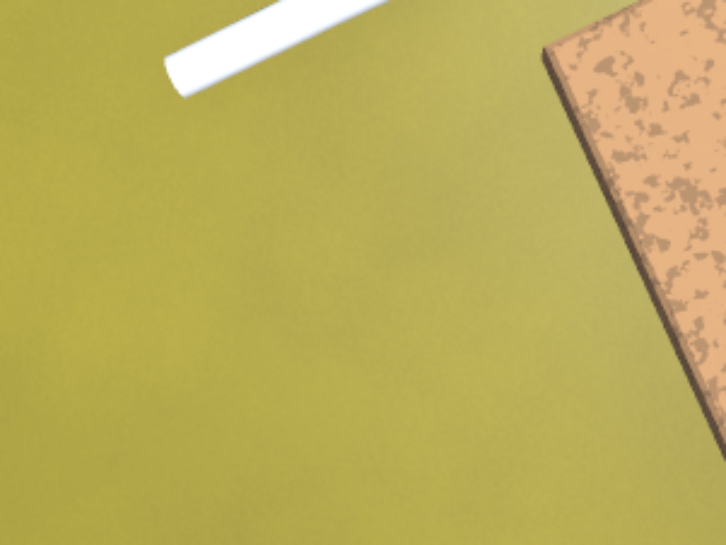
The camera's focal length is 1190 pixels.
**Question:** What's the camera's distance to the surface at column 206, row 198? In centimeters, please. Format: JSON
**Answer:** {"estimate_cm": 18.4}

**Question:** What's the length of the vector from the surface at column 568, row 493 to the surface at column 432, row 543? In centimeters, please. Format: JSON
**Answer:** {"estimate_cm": 2.2}

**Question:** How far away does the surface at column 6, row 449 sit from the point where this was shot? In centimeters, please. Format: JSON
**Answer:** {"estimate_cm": 19.3}

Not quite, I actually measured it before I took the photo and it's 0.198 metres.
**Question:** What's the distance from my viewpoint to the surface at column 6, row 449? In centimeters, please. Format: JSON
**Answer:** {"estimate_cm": 19.8}

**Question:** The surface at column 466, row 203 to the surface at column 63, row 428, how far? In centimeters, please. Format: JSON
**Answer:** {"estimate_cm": 7.6}

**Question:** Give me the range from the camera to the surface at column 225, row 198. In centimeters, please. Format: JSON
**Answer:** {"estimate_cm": 18.8}

